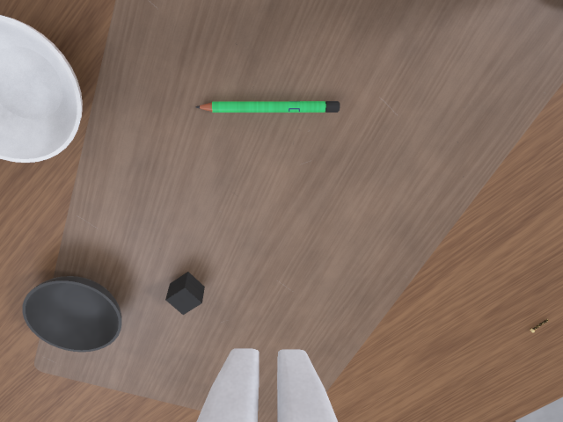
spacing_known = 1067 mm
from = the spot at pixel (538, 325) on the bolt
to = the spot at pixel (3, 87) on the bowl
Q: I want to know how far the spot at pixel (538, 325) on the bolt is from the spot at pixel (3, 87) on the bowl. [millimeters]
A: 1067 mm
